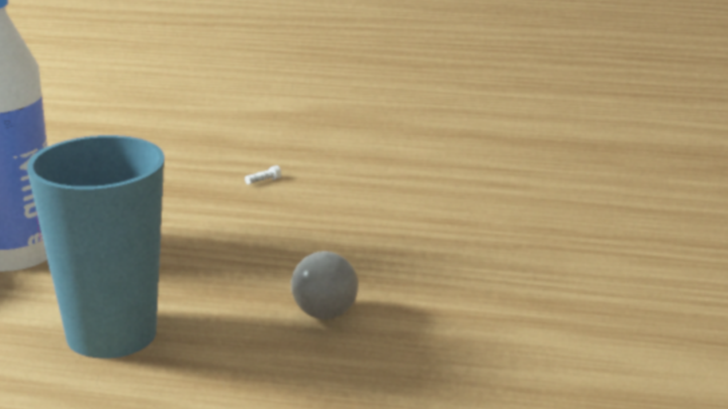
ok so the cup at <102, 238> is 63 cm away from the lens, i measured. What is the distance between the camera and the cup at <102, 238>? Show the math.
Distance from the camera: about 63.0 cm (as stated)
No estimate is needed, so the answer is 63.0 cm.
